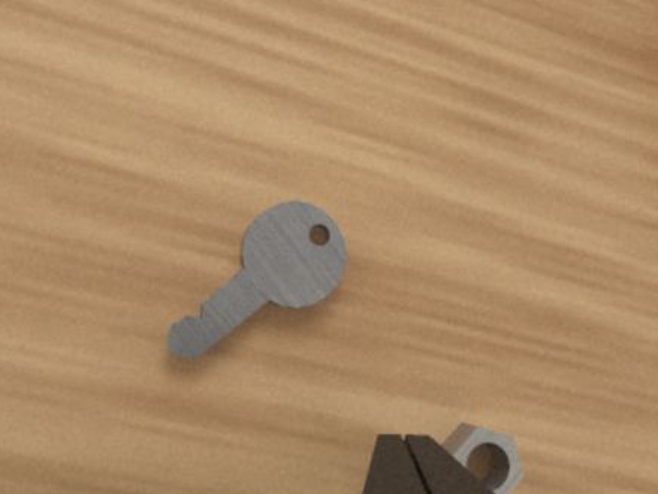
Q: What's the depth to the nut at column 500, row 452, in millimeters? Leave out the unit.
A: 137
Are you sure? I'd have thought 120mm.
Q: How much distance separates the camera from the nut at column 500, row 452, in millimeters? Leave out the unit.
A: 137
